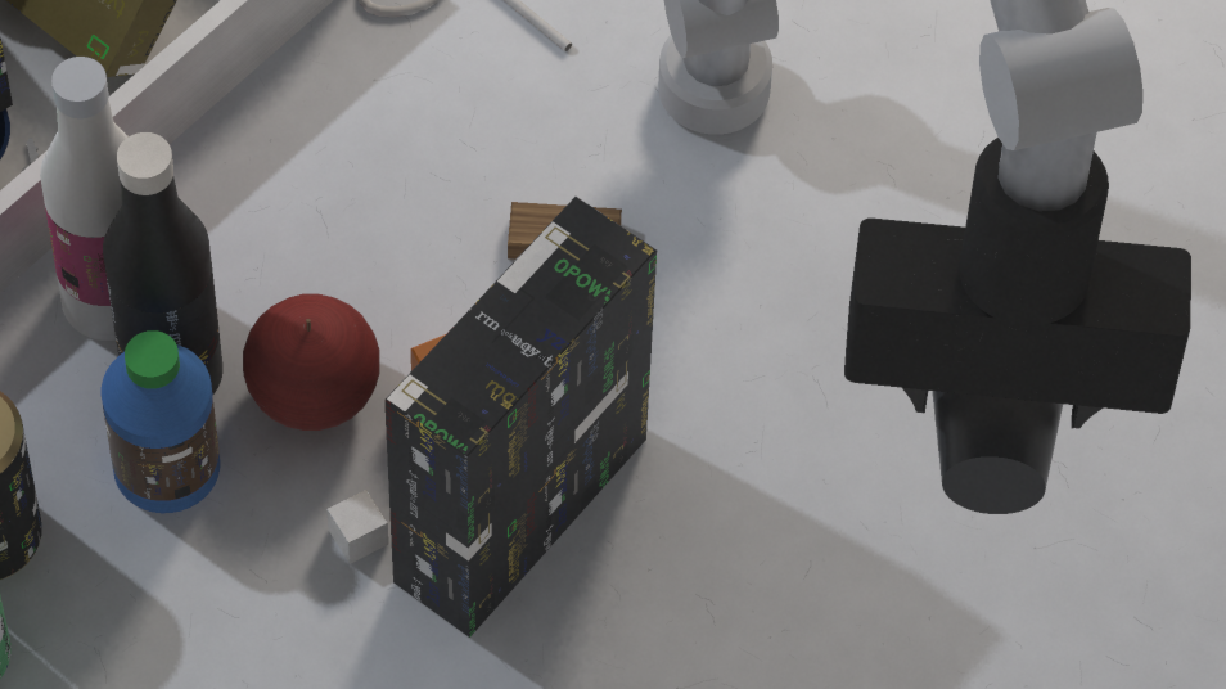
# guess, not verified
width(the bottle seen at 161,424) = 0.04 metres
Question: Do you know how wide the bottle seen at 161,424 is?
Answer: About 0.06 metres.

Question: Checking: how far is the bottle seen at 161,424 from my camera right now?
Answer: 2.33 metres, roughly.

